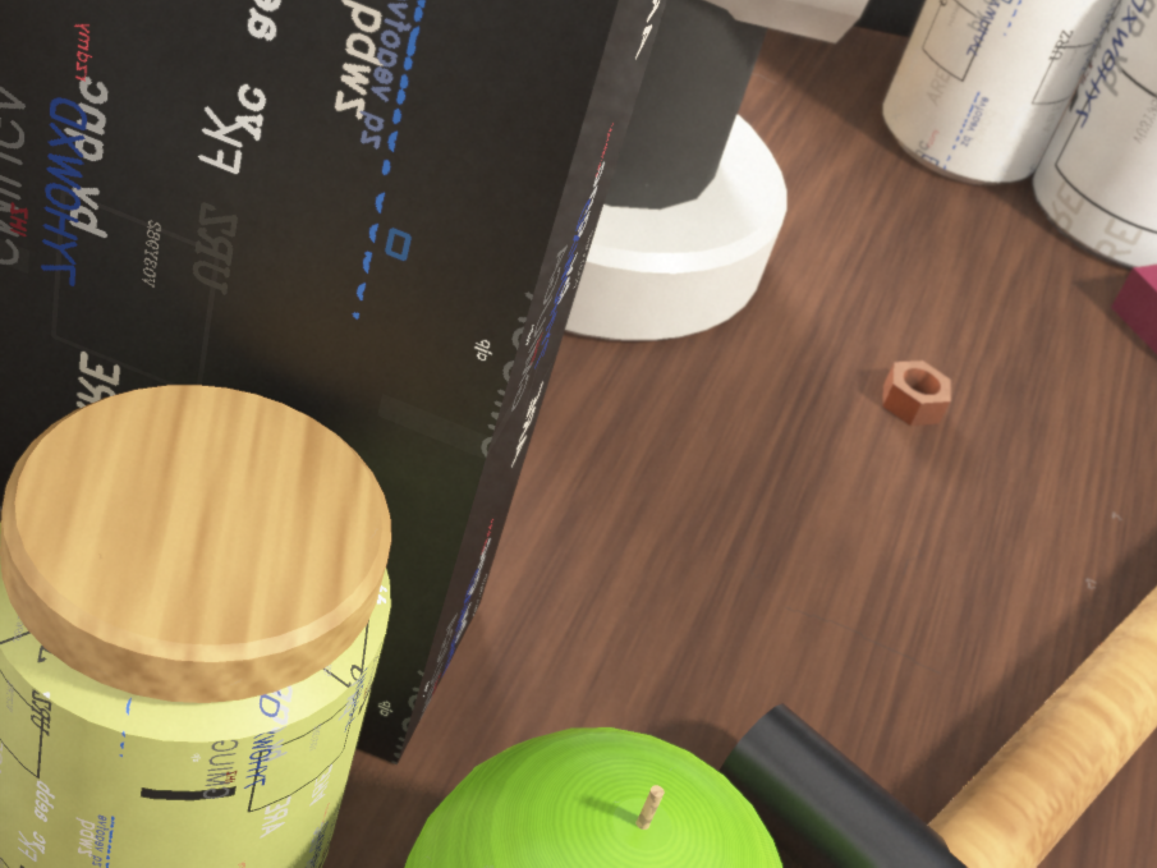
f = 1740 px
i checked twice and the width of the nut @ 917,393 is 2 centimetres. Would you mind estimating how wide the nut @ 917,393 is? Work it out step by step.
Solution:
Real size = 2.0 cm, as given
So the width is 2.0 cm.
